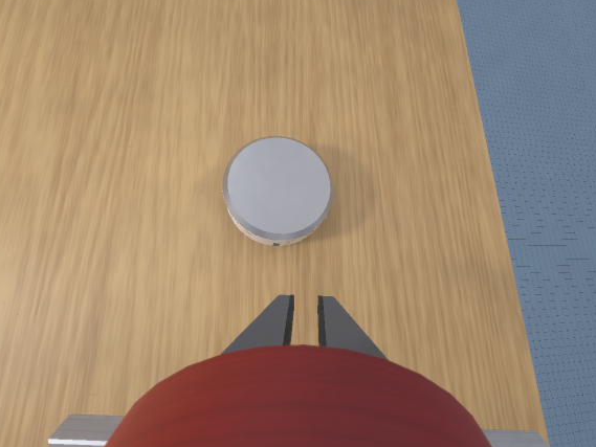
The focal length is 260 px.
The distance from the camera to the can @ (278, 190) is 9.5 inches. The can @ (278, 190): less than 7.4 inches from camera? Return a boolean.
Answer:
False
